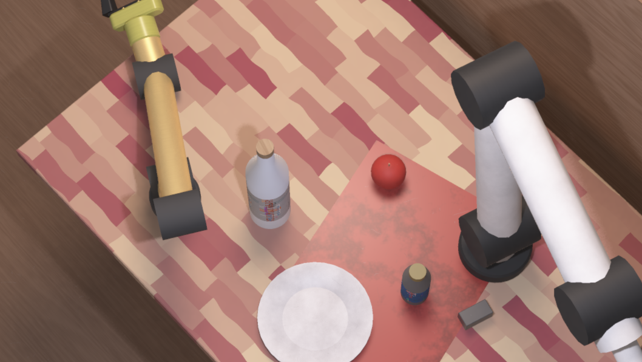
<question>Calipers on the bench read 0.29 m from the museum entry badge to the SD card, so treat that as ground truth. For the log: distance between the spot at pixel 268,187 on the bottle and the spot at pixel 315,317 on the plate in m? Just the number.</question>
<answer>0.27</answer>
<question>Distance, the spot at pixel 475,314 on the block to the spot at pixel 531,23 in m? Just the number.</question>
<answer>0.53</answer>
